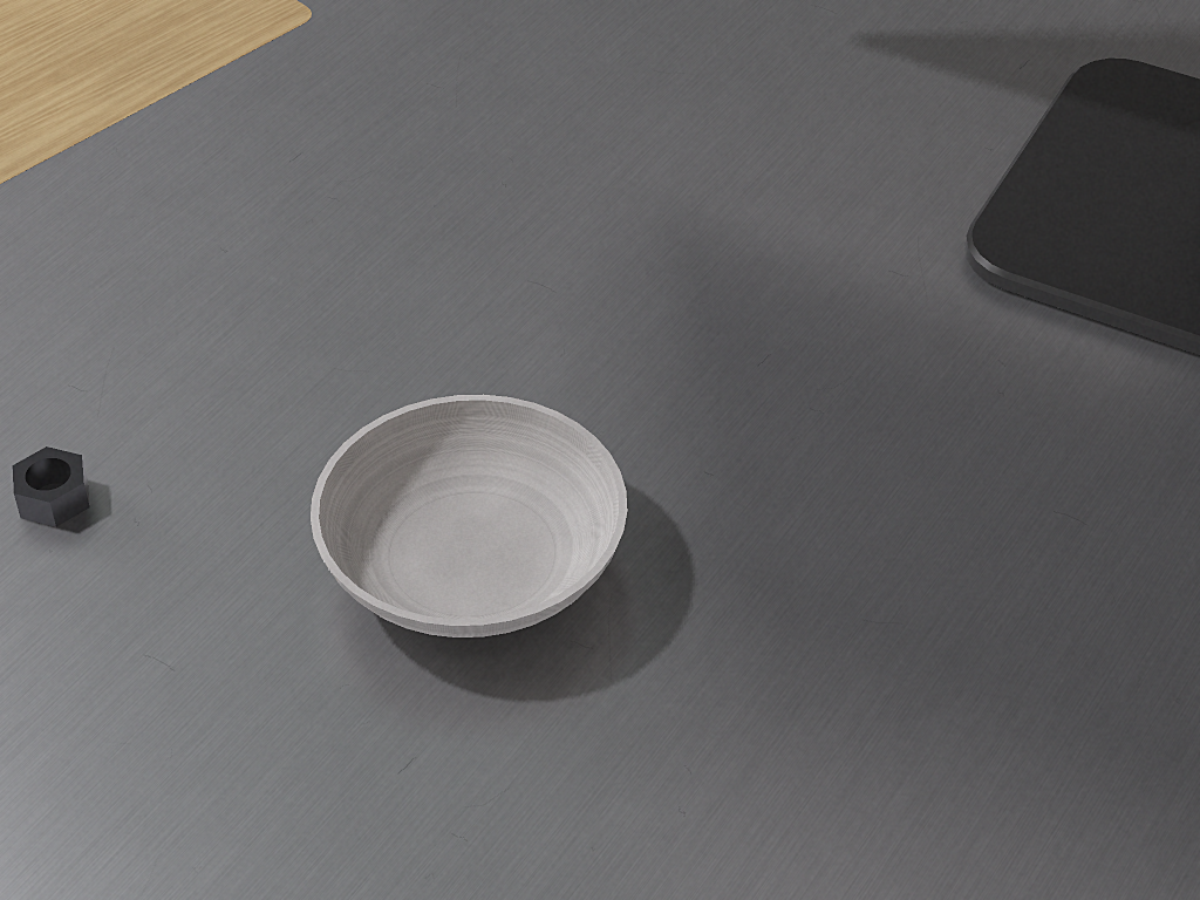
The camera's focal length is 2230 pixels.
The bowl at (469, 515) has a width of 112 millimetres.
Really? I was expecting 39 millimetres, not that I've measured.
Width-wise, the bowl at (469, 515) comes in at 112 millimetres.
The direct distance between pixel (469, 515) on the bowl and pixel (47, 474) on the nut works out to 161 millimetres.
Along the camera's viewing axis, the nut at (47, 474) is 841 millimetres out.
